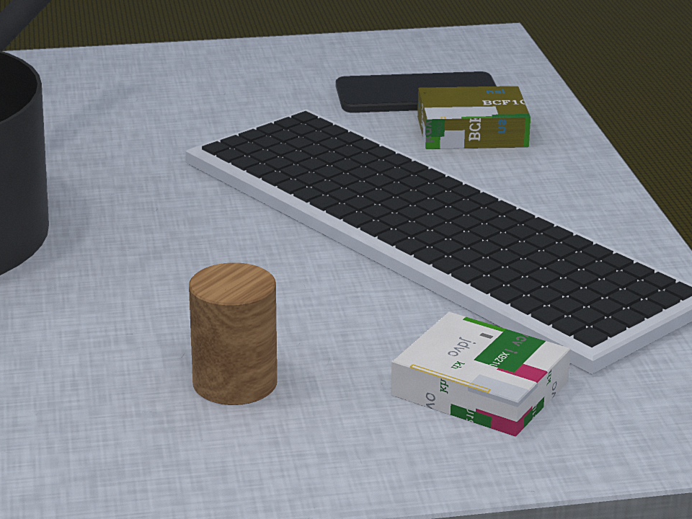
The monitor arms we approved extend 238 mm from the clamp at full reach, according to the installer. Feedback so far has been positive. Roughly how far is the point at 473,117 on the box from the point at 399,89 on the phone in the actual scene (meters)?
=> About 0.123 meters.
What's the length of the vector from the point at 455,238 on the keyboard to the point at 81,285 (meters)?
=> I'd say 0.272 meters.
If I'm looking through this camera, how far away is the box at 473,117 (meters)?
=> Estimated at 1.436 meters.
